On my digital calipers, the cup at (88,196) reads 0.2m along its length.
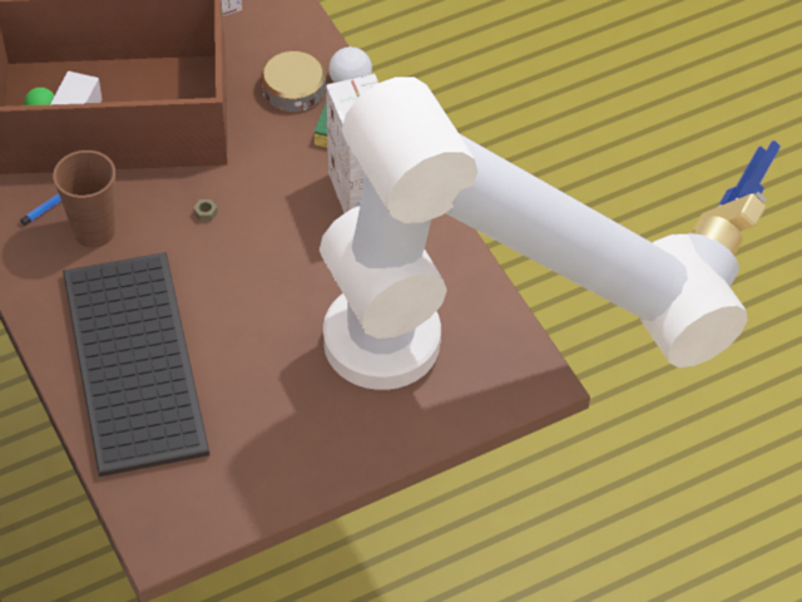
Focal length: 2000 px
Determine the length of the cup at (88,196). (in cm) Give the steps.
Physical size ≈ 20.0 cm (from the question)
So the length is 20.0 cm.
